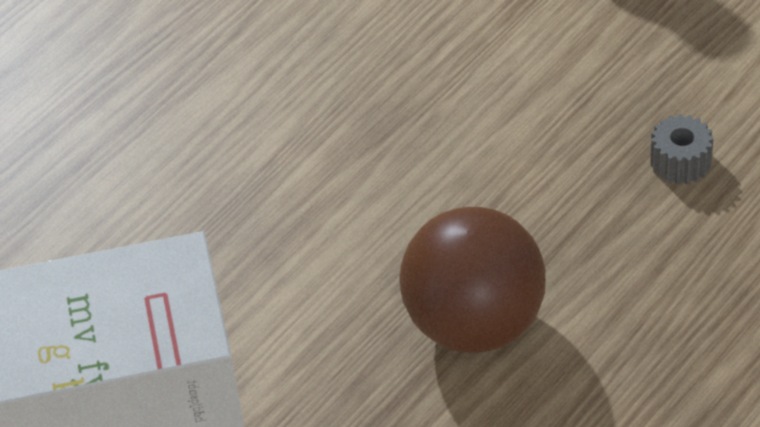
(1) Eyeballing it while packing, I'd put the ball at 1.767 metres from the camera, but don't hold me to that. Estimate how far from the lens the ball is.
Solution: Somewhere near 1.05 metres.
